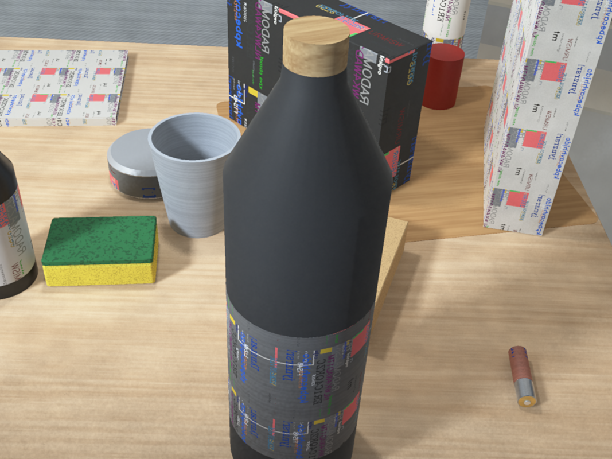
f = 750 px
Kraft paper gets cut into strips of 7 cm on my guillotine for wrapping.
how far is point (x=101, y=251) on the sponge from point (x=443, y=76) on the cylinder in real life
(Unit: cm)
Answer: ~45.7 cm
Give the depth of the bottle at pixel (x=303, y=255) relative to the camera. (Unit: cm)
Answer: ~36.7 cm
